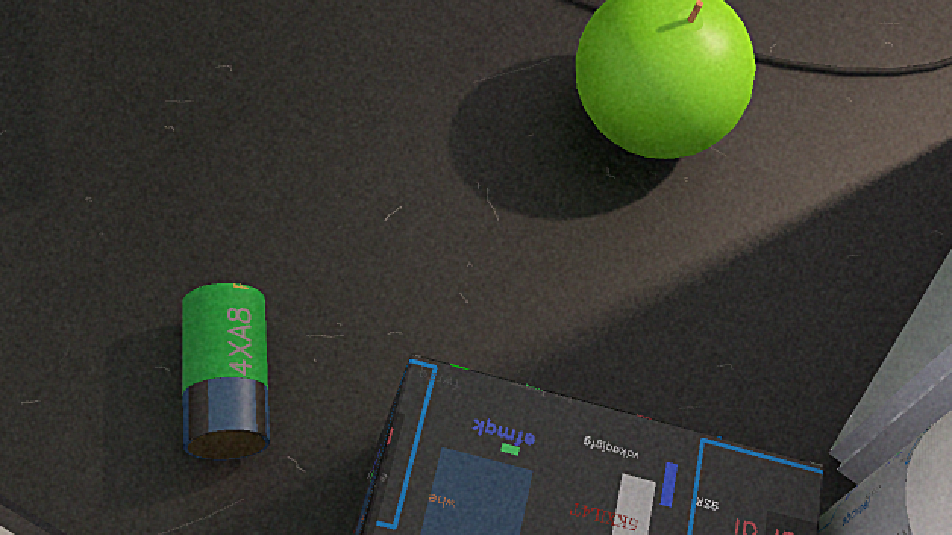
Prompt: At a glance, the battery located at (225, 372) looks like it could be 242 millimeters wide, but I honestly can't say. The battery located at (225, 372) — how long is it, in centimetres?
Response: 5.4

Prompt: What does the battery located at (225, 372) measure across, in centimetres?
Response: 2.5

